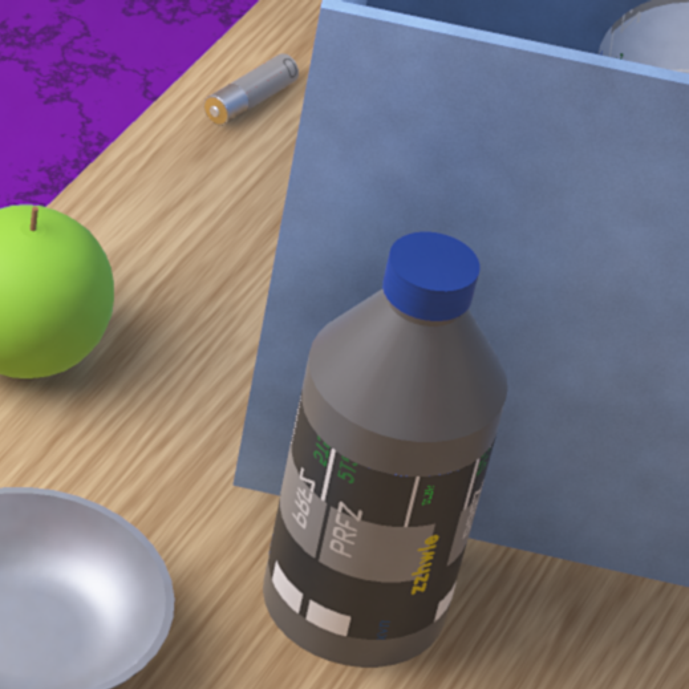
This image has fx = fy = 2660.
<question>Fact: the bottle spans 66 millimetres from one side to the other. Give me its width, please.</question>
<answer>66 millimetres</answer>
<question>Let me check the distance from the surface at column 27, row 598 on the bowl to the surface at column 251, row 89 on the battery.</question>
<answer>319 millimetres</answer>
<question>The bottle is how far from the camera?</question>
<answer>882 millimetres</answer>
